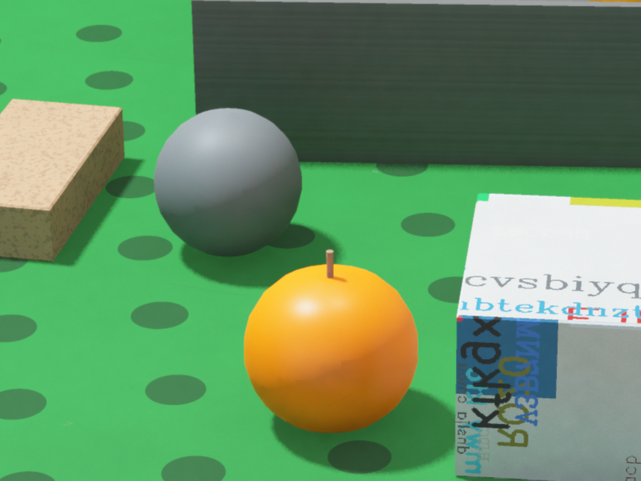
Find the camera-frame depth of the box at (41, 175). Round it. 43 inches
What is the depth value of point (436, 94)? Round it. 45 inches
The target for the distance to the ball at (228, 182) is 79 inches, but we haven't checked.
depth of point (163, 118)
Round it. 47 inches
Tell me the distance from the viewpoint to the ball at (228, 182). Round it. 41 inches
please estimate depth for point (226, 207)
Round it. 41 inches
